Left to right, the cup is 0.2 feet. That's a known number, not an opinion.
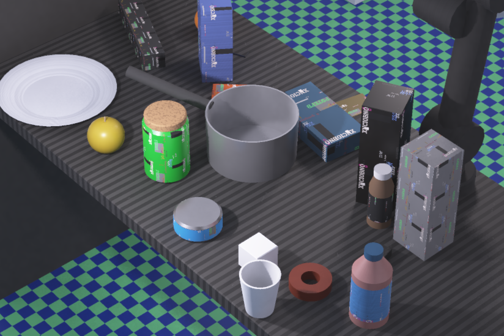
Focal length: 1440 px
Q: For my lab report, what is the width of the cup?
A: Edge to edge, the cup spans 0.2 feet.
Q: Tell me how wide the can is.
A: The can has a width of 0.3 feet.
